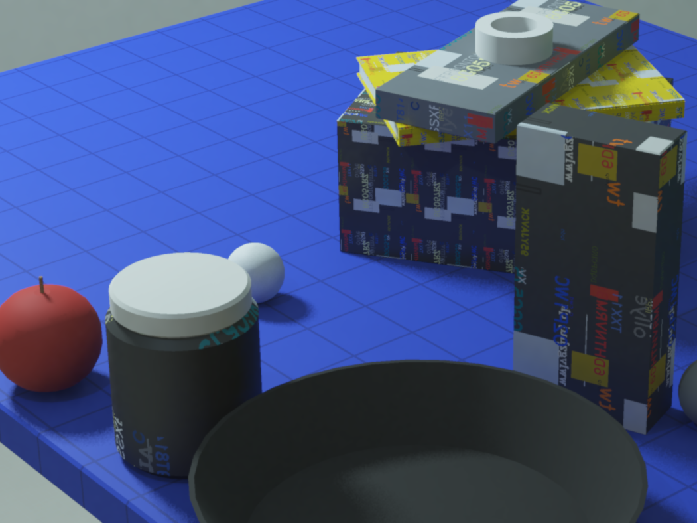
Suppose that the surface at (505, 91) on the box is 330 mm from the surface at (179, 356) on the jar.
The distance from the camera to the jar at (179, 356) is 1144 mm.
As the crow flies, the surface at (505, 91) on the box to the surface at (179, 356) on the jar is 330 mm.
